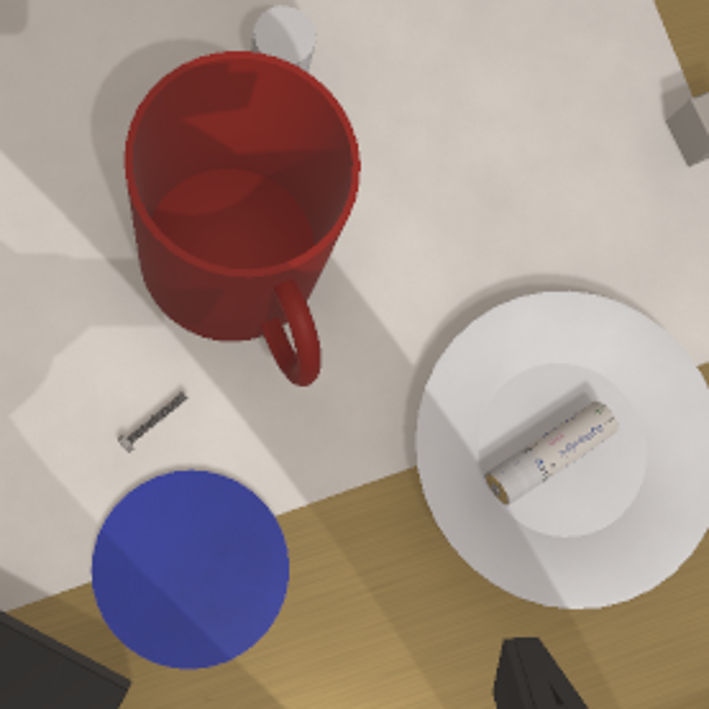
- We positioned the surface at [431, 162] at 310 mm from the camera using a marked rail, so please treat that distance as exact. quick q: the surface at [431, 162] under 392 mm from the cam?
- Yes
